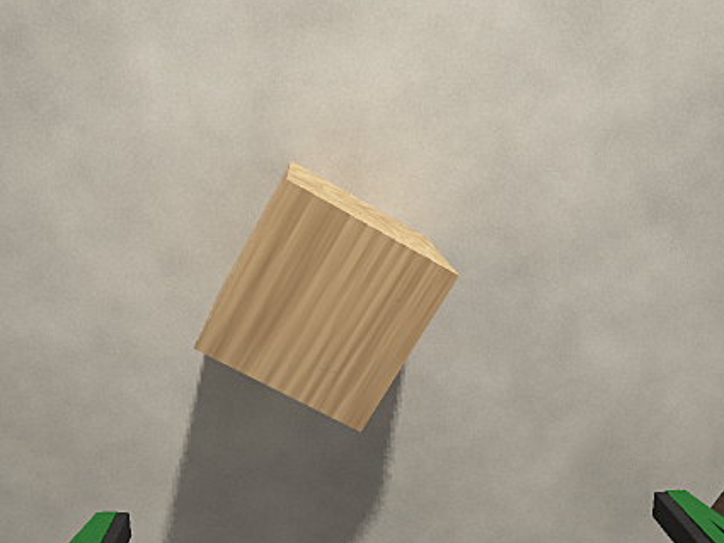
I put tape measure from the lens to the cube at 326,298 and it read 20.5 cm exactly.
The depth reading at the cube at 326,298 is 20.5 cm.
